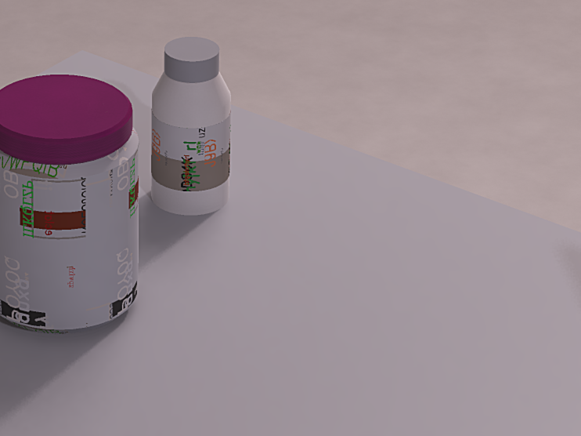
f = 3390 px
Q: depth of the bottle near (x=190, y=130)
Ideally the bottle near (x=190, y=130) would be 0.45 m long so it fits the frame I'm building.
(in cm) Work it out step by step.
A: Physical size ~ 9.8 cm
Edge pixels: (191, 37), (191, 215)
Apparent size = 215 - 37 = 178 px
Distance from the camera = focal length * physical size / apparent size = 3390 * 9.8 / 178 = 186.6 cm
